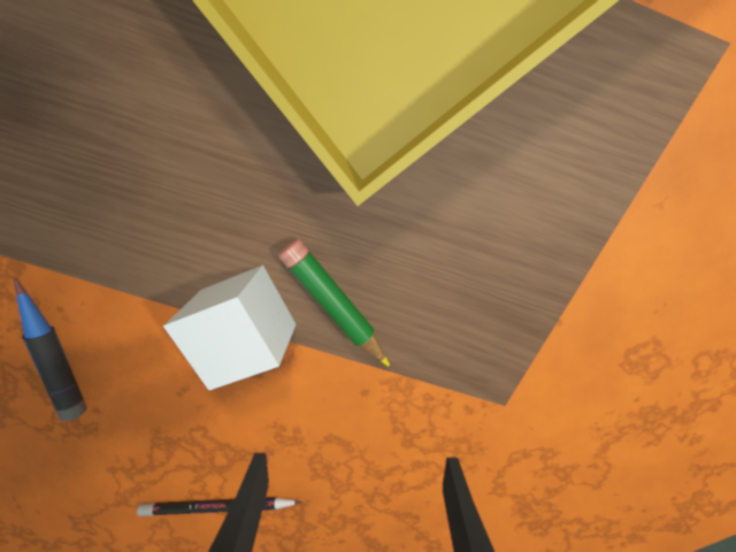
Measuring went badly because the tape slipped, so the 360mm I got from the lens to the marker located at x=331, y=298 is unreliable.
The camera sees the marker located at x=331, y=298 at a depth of 213mm.
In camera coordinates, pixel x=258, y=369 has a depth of 199mm.
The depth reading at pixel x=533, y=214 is 206mm.
